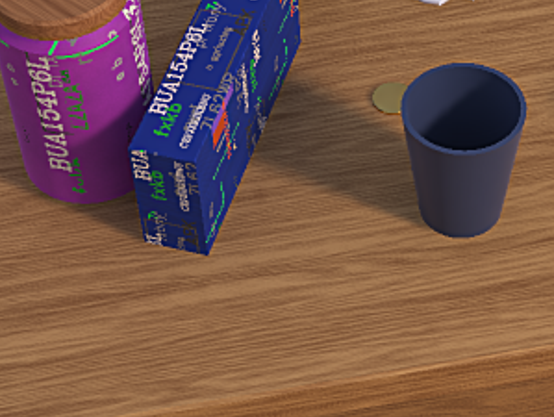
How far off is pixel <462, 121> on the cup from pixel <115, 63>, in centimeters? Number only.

19.7

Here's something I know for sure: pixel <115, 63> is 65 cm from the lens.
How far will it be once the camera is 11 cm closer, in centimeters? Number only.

54

